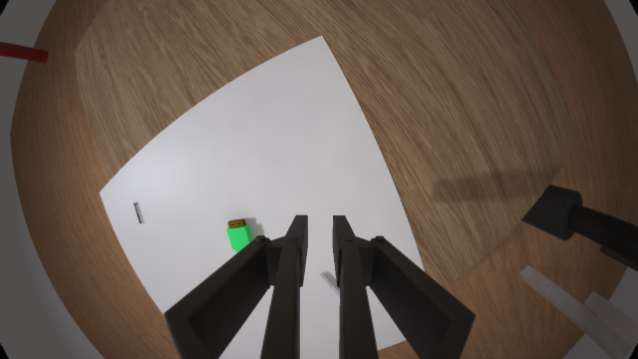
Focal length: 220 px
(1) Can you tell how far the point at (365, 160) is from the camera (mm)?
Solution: 229
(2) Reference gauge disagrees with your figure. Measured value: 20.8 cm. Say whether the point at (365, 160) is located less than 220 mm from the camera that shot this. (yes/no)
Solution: yes
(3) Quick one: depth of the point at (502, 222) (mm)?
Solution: 208
